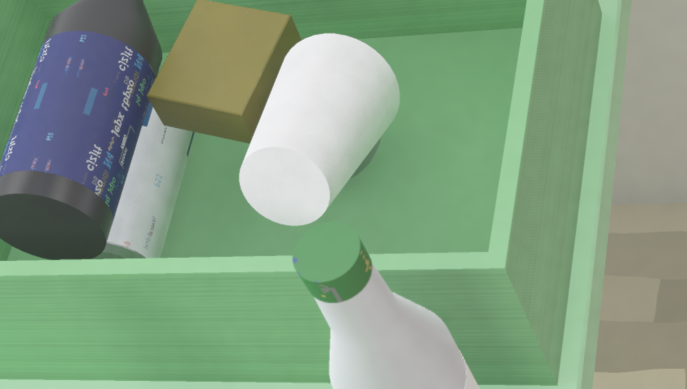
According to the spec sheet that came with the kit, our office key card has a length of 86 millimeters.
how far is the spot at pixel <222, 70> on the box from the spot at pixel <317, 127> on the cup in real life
About 116 millimeters.

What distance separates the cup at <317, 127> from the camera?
Maybe 849 millimeters.

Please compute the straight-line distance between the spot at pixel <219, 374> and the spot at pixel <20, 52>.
Roughly 277 millimeters.

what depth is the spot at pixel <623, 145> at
Estimated at 1632 millimeters.

